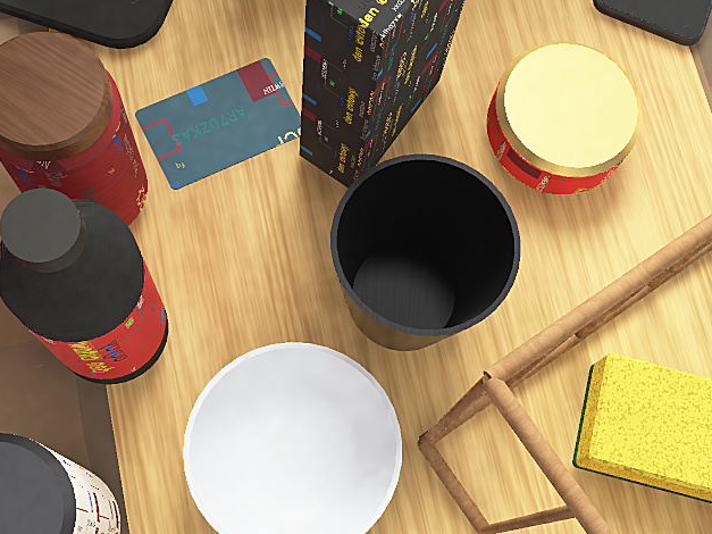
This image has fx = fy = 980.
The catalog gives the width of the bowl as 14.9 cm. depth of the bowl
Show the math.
Real size = 14.9 cm (your figure)
Opposite edges: (215, 529), (370, 374)
Size in pixels = sqrt((370 - 215)^2 + (529 - 374)^2) = 219 px
Depth = focal length * real size / size in pixels = 980 * 14.9 / 219 = 66.7 cm
